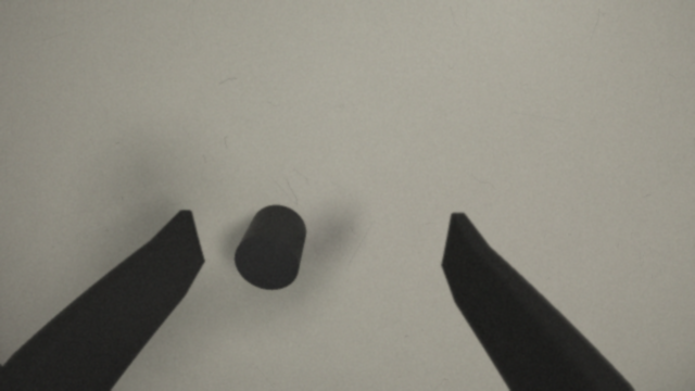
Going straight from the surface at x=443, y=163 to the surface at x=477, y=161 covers 18 millimeters.
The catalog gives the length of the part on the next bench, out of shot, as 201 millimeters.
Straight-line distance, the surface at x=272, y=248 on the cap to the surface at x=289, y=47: 88 millimeters.
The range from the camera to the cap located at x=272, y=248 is 135 millimeters.
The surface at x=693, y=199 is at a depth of 162 millimeters.
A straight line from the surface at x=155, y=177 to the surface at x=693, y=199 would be 397 millimeters long.
